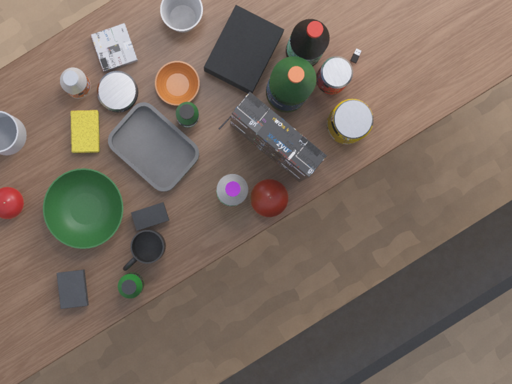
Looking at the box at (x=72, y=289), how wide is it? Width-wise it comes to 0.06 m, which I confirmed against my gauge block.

0.06 m

